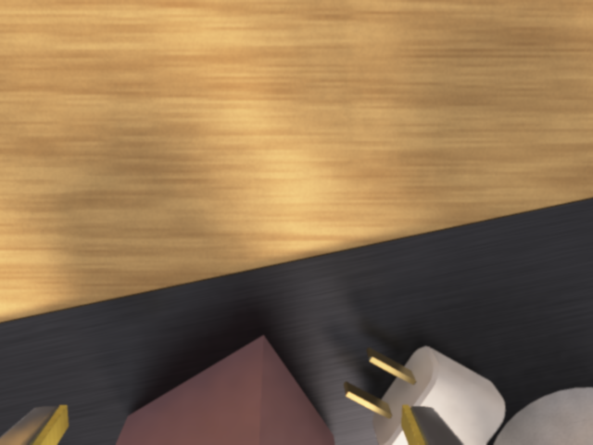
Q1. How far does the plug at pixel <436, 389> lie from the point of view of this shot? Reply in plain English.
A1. Estimated at 0.166 m.

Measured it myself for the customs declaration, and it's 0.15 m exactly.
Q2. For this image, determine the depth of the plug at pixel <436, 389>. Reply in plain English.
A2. 0.15 m, going by the figure you gave.

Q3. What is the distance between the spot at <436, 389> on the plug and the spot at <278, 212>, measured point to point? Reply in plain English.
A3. It comes to 0.06 m.

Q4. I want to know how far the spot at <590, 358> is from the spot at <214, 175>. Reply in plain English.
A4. 0.117 m

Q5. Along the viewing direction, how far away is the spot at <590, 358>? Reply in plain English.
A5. It's 0.17 m away.

